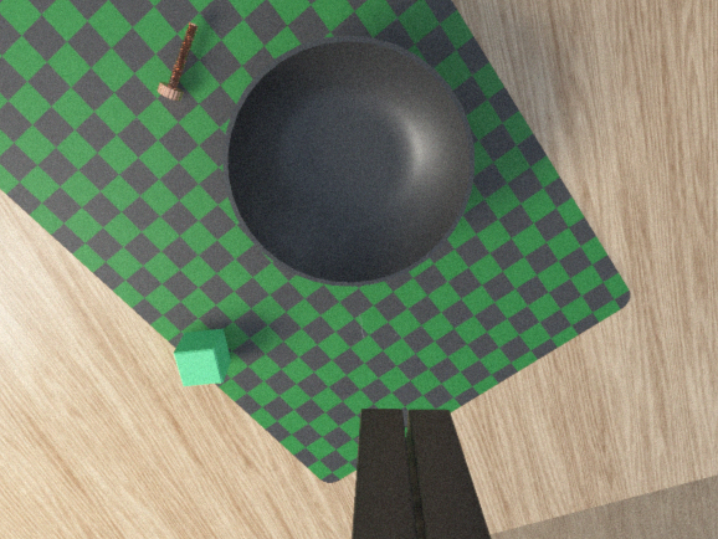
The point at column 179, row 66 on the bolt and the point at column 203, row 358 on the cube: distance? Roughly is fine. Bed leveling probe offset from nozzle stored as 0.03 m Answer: 0.2 m
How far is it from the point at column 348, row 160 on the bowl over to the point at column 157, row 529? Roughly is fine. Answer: Around 0.39 m.
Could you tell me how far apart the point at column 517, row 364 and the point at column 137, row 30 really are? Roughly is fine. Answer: The distance is about 0.36 m.
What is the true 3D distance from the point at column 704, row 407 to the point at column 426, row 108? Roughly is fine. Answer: approx 0.36 m
